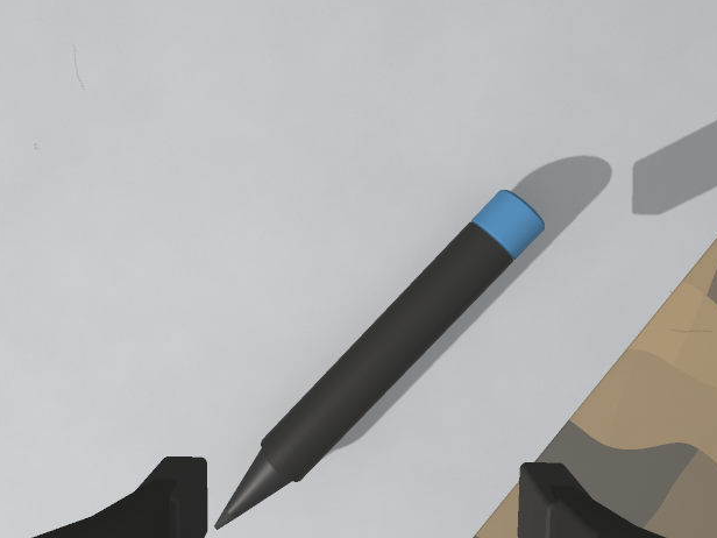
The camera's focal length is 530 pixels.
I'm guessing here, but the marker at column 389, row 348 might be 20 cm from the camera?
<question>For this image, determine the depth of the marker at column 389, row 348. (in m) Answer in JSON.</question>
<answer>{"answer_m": 0.164}</answer>
